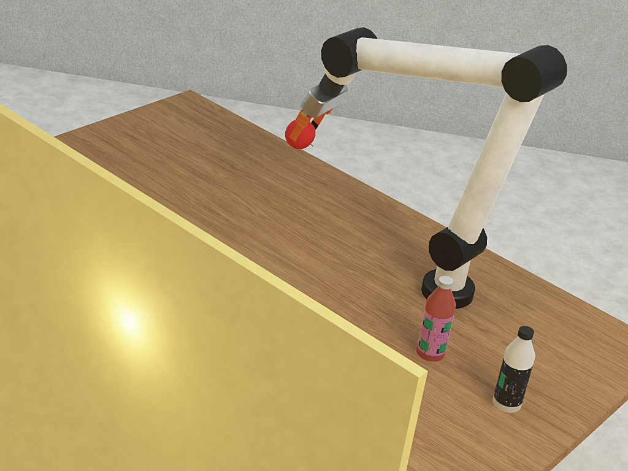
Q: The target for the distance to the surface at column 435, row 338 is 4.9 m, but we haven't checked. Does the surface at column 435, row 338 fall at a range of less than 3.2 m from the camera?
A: Yep
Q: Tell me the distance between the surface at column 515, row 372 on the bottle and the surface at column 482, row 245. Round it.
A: 0.4 m
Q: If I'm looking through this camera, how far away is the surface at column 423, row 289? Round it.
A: 2.6 m
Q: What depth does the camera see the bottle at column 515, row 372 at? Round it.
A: 2.2 m
